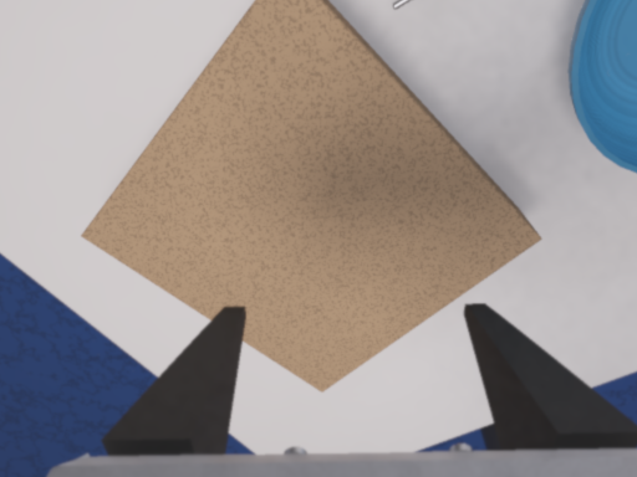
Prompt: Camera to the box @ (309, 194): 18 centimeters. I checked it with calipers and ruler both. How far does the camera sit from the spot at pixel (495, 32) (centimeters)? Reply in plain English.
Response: Depth: 17 centimeters.

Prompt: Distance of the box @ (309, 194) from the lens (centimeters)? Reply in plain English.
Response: It's 18 centimeters away.

